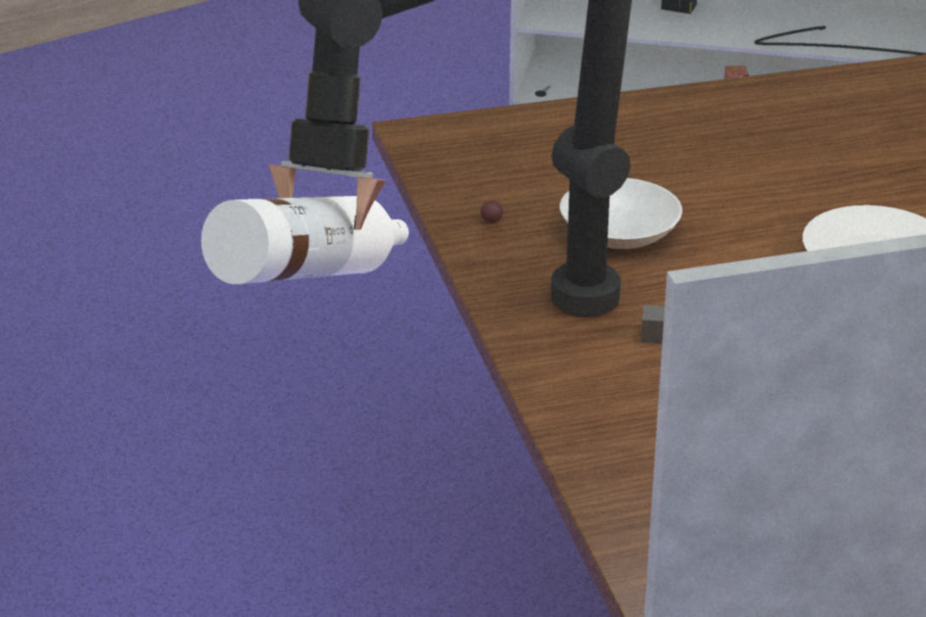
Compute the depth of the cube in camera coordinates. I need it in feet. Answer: 8.1
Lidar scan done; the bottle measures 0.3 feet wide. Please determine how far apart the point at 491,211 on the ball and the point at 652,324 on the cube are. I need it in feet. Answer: 1.2
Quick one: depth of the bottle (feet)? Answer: 7.6
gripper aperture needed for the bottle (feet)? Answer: 0.3
